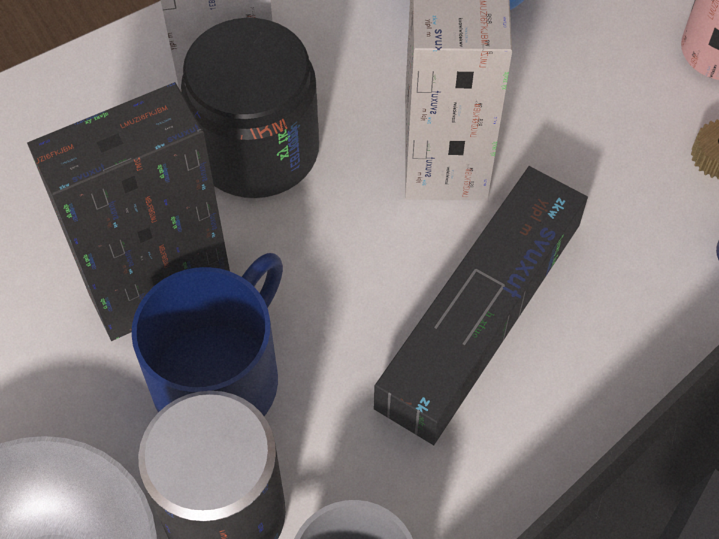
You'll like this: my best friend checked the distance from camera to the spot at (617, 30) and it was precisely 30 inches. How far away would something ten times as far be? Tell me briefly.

Going by the figure you gave, it's 300 inches.

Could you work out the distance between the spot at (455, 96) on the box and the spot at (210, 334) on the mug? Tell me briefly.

7 inches

